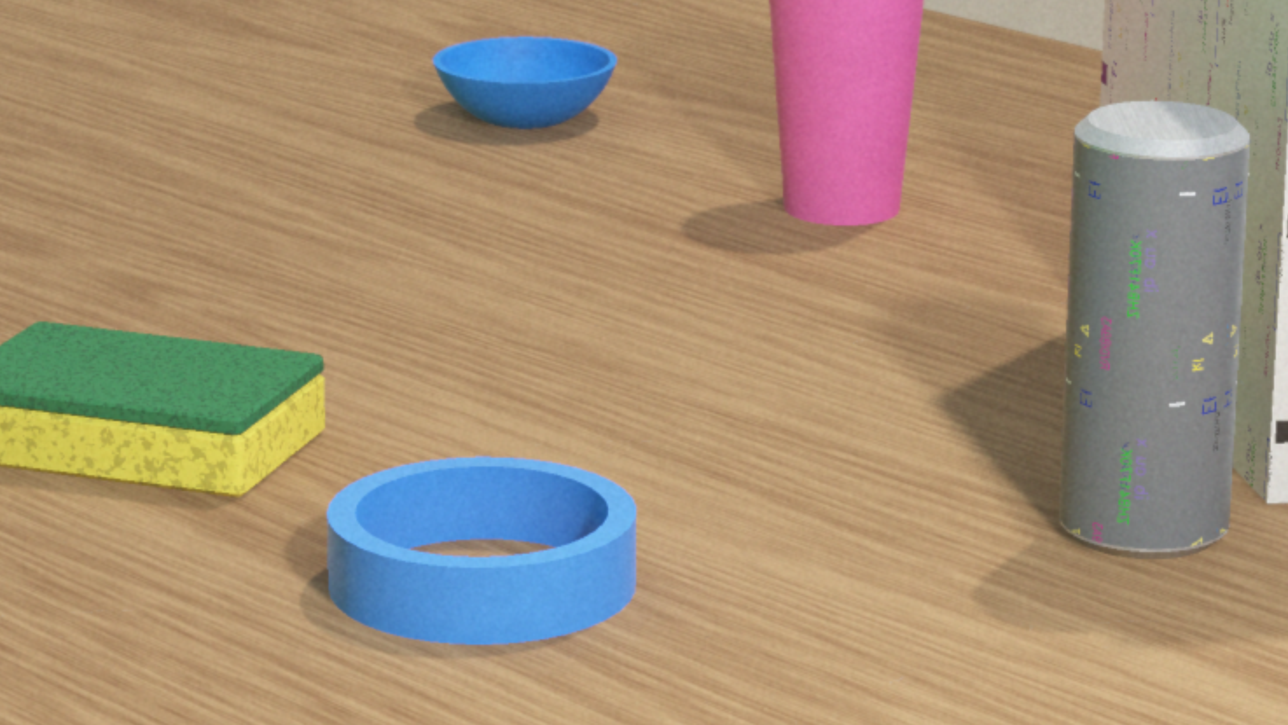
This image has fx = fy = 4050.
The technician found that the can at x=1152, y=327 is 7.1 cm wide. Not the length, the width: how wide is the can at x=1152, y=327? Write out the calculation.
Actual size ≈ 7.1 cm (your figure)
No estimate is needed, so the answer is 7.1 cm.
